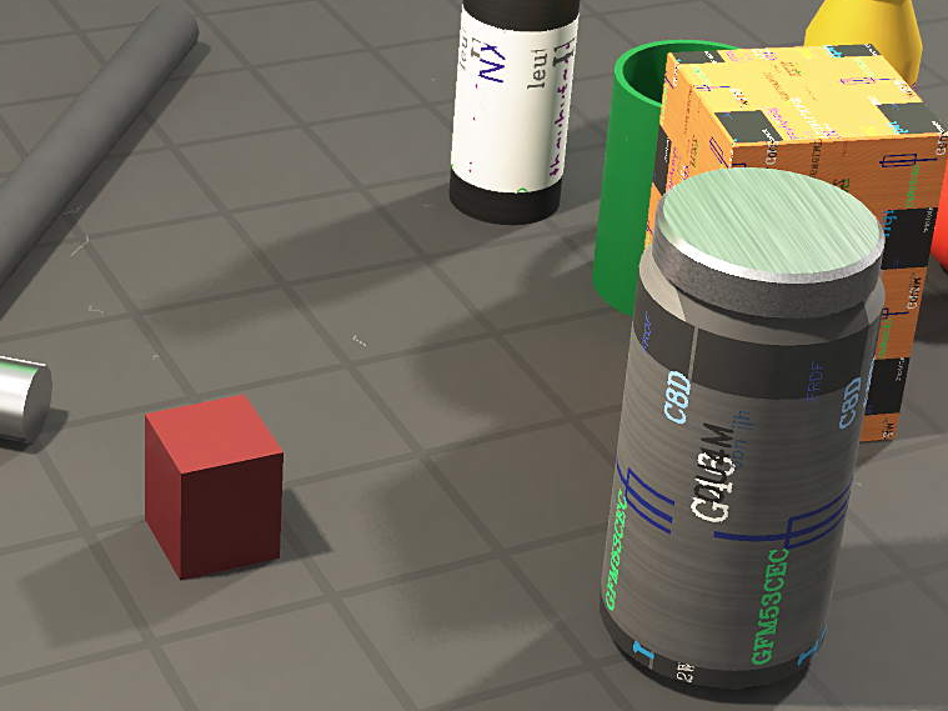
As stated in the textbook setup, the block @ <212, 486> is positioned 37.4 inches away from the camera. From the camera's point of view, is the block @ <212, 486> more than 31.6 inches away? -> yes
